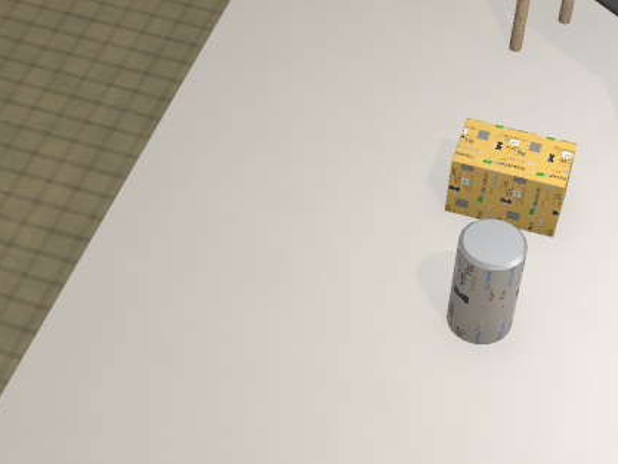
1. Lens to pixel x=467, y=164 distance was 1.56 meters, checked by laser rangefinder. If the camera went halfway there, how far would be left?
0.78 meters
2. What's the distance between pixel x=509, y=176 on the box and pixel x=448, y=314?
around 0.16 meters
